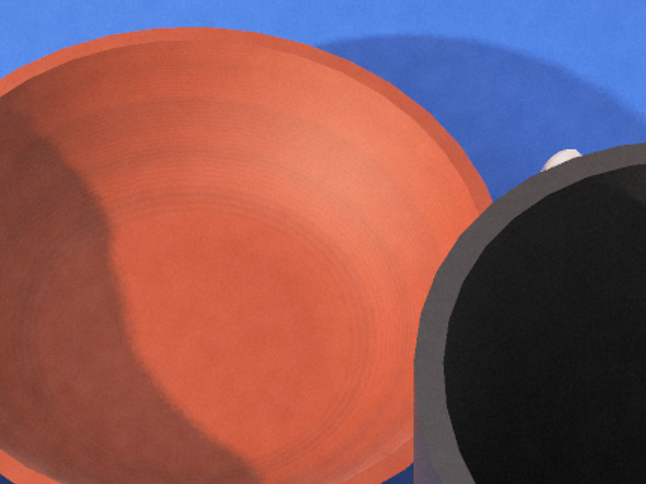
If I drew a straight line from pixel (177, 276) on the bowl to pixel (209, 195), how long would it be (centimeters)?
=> 1.7 centimeters
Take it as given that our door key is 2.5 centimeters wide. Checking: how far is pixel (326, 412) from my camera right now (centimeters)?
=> 31.7 centimeters
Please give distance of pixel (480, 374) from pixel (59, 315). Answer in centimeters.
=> 10.8 centimeters
